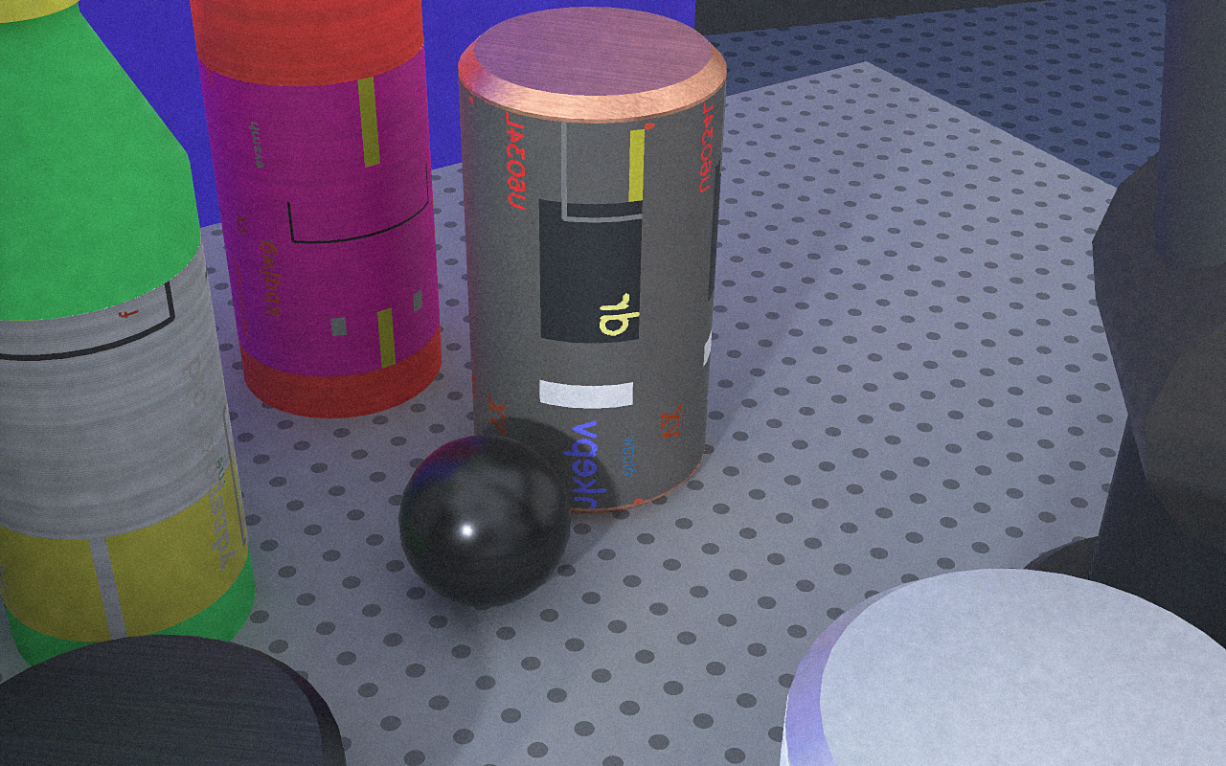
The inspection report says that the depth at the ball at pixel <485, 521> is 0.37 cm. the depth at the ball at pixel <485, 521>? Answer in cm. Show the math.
0.37 cm can't be right, so I'll go by the picture.
True size ≈ 4.1 cm
Opposite edges: (398, 520), (570, 520)
Size in pixels = 570 − 398 = 172 px
Focal length ≈ 1520 px
Distance from the camera = focal length × true size ÷ size in pixels = 1520 × 4.1 ÷ 172 = 36.2 cm
